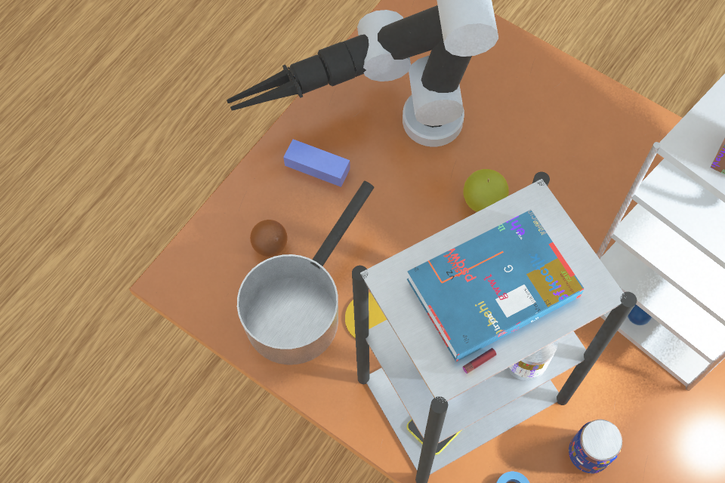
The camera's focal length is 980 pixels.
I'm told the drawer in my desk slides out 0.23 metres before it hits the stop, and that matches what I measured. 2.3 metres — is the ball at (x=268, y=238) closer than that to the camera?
Yes
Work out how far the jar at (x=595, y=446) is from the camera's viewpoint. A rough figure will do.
Roughly 1.5 metres
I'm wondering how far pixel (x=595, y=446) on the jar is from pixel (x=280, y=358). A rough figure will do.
Roughly 0.5 metres
